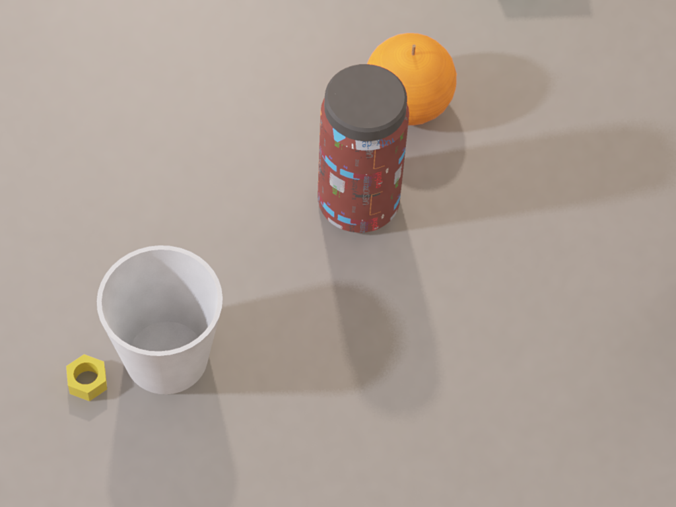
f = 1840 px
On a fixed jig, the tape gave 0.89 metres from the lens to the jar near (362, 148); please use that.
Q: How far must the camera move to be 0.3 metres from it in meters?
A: 0.59 metres
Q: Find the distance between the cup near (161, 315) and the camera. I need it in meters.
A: About 0.93 metres
